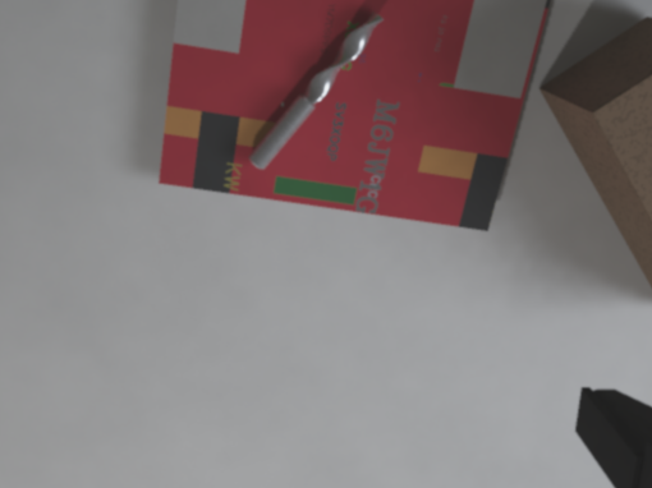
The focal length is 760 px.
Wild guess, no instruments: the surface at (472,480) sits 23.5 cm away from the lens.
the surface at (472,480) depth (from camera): 48.4 cm
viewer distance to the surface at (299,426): 46.1 cm
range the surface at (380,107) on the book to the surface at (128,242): 15.3 cm
